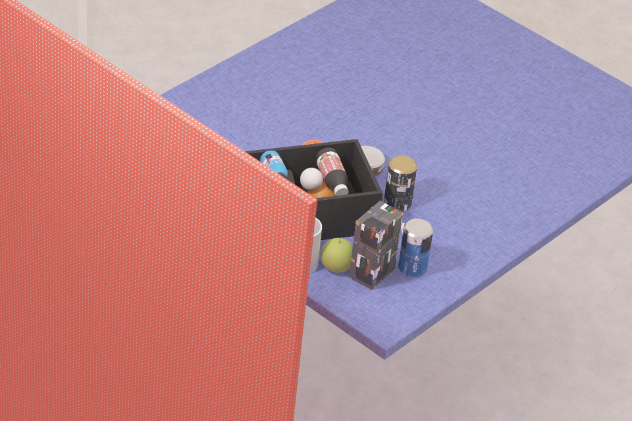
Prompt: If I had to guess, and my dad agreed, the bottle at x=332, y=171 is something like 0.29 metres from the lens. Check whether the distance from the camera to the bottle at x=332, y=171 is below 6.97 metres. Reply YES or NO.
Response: YES

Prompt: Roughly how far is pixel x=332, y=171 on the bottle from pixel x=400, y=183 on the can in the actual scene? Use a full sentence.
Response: In the real scene, pixel x=332, y=171 on the bottle and pixel x=400, y=183 on the can are separated by 0.16 metres, point to point.

